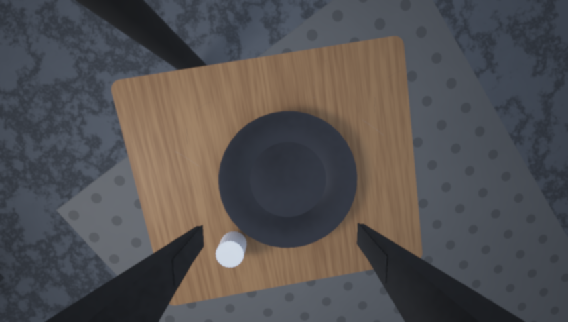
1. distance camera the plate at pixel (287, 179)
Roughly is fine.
The plate at pixel (287, 179) has a depth from the camera of 0.32m.
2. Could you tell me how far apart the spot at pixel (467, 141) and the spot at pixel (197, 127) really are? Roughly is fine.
A straight line from the spot at pixel (467, 141) to the spot at pixel (197, 127) would be 0.41m long.
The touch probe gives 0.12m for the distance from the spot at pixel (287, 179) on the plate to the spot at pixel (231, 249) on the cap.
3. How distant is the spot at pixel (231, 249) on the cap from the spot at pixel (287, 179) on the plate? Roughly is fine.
A straight line from the spot at pixel (287, 179) on the plate to the spot at pixel (231, 249) on the cap would be 0.12m long.
